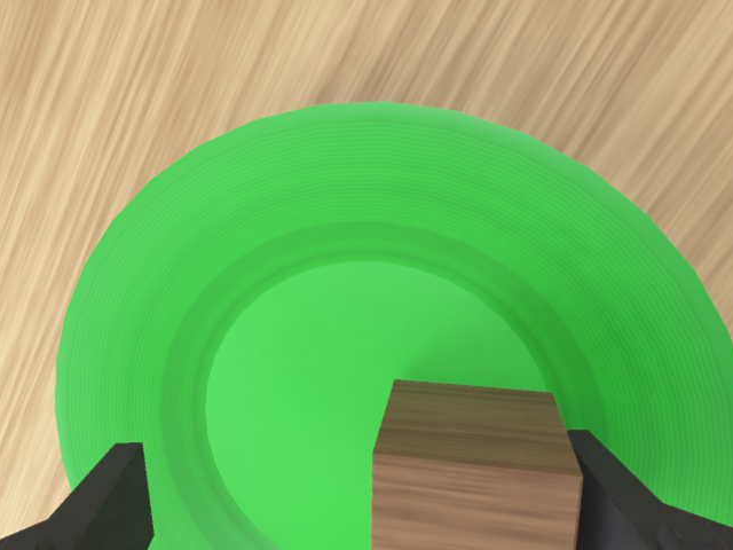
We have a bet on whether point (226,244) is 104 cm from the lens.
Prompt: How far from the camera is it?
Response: 12 cm

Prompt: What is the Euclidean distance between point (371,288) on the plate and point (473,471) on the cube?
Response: 5 cm

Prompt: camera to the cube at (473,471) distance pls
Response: 9 cm

